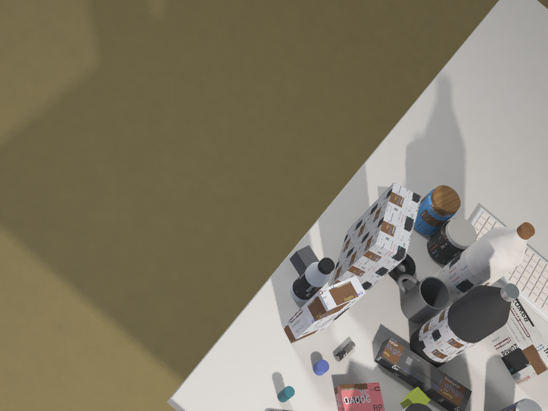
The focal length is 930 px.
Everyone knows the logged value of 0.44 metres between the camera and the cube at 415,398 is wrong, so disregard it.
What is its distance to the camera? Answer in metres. 1.82 metres
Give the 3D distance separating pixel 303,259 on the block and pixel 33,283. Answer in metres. 1.07 metres
